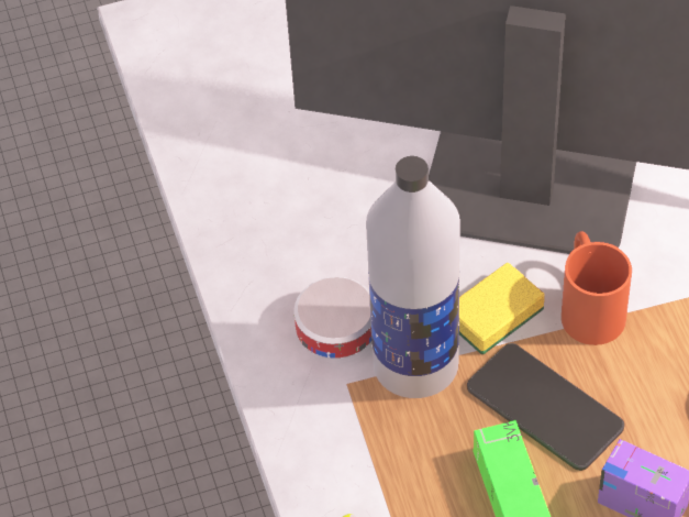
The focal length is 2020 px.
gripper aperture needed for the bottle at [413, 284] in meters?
0.09 m
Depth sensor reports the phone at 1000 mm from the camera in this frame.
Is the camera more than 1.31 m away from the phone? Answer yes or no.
no
